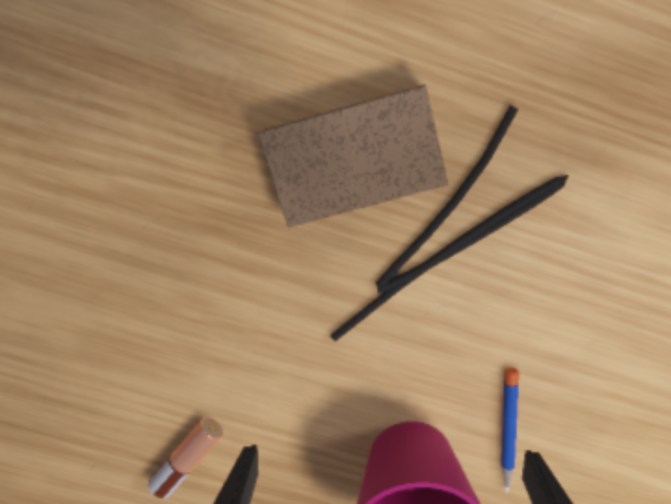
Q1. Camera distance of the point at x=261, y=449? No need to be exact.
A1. 0.4 metres

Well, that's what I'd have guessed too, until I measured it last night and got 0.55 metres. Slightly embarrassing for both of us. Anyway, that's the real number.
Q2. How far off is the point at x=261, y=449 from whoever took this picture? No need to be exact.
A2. 0.55 metres

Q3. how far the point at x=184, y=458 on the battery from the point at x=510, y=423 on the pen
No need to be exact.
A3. 0.31 metres

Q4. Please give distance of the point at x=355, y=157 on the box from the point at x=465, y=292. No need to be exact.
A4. 0.16 metres

